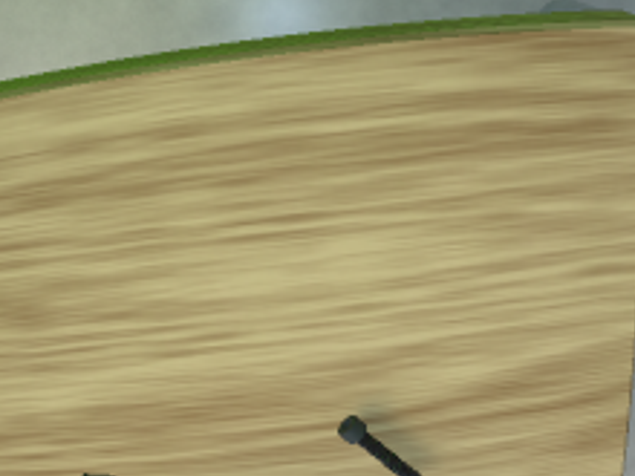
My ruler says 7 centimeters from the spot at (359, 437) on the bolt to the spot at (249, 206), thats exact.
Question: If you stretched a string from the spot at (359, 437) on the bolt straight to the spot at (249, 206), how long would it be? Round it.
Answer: 7 centimeters, going by the figure you gave.

